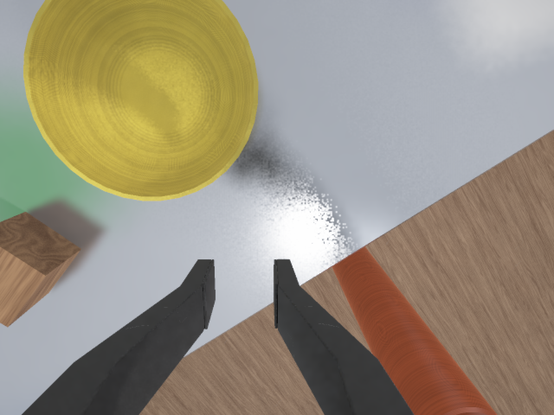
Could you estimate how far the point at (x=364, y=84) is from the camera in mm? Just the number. 286
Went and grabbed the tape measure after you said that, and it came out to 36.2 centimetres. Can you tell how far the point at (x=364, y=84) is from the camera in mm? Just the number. 362
